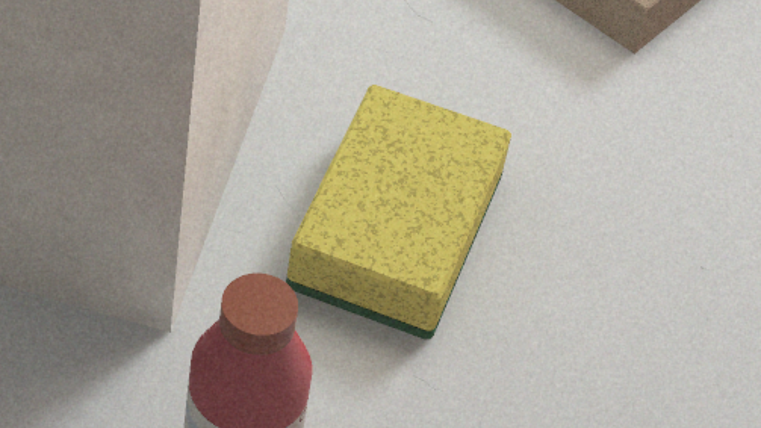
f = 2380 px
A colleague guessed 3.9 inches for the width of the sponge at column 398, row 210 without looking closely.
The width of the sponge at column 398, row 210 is 2.9 inches.
